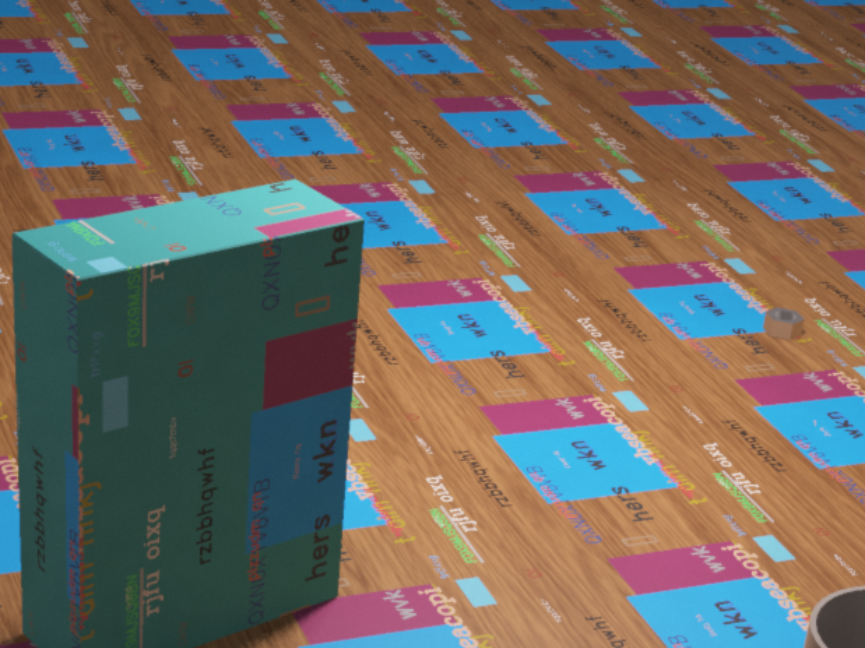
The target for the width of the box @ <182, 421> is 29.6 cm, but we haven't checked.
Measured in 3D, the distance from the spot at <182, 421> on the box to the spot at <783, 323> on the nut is 62.4 cm.
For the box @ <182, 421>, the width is 17.2 cm.
